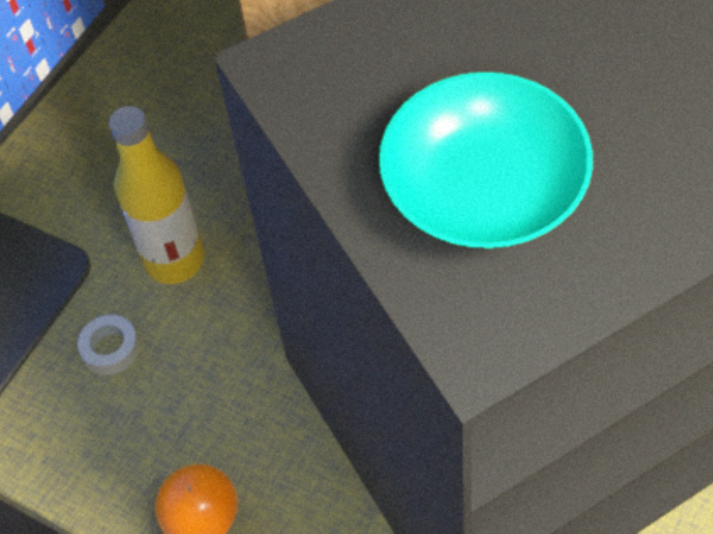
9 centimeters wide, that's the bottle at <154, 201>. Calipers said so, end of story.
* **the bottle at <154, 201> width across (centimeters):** 9
